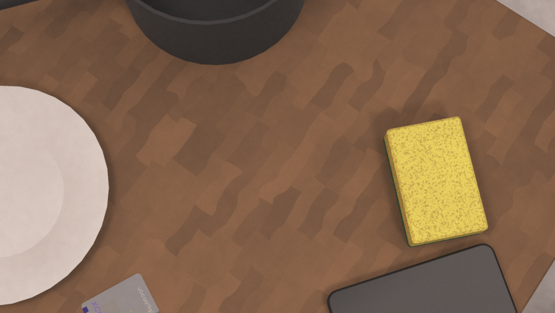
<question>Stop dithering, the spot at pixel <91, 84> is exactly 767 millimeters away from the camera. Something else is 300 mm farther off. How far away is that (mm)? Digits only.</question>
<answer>1067</answer>
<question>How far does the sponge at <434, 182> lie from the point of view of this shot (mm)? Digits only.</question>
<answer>715</answer>
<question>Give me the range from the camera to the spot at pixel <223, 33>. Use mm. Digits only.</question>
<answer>693</answer>
